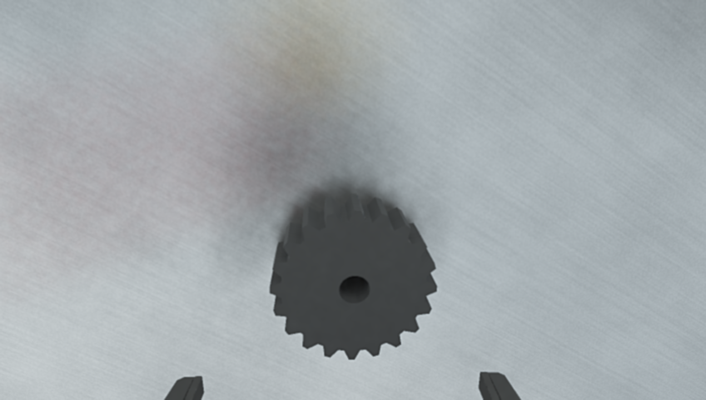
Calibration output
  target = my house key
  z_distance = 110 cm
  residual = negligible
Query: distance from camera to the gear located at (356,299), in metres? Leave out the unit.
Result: 0.137
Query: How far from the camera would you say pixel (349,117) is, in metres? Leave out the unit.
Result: 0.132
